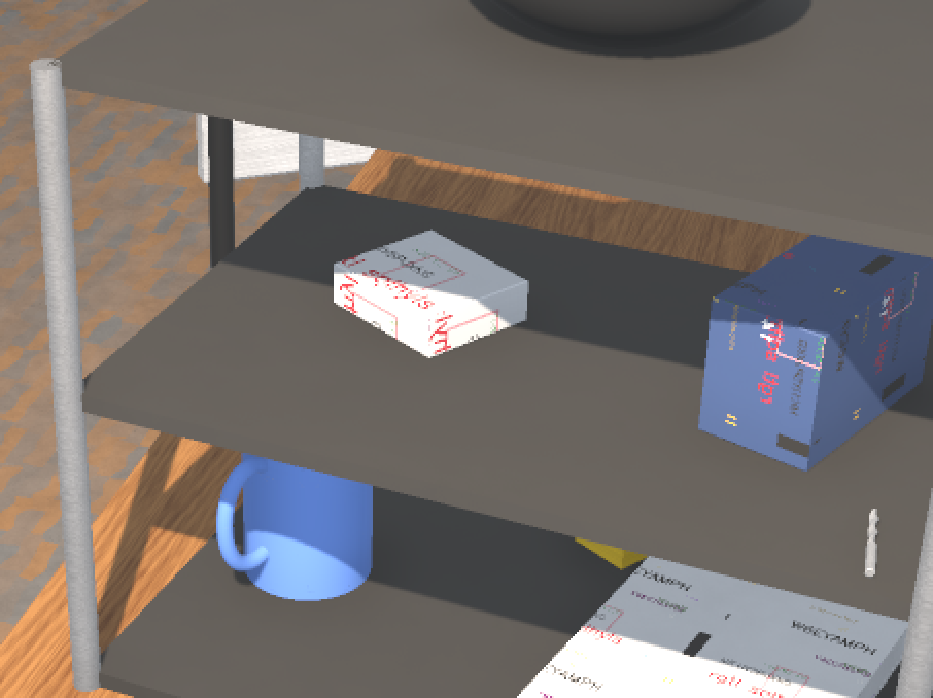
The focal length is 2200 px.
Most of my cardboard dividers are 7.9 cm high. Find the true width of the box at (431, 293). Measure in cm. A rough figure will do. Close to 9 cm.
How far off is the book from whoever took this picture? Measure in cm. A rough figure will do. 123 cm.
